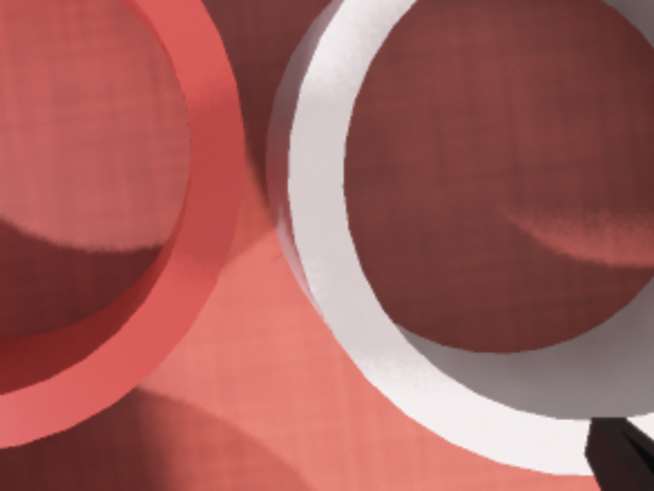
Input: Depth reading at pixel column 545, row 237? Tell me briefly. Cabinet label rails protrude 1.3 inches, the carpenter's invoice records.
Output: About 8.7 inches.
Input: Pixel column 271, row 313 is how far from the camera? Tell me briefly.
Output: Looks like 8.5 inches.
